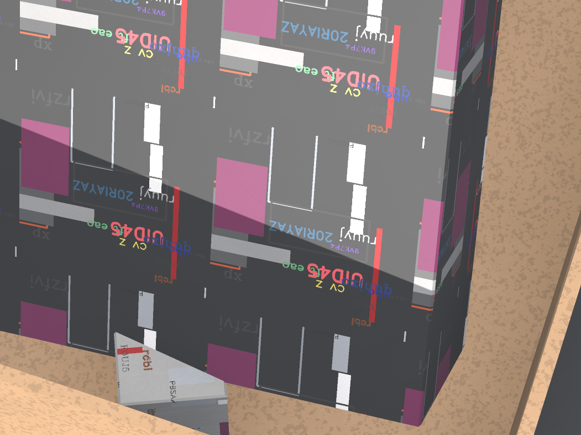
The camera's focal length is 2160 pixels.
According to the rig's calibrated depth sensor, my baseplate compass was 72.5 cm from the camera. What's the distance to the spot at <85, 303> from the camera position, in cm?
76.7cm

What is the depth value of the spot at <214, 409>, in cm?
77.3cm

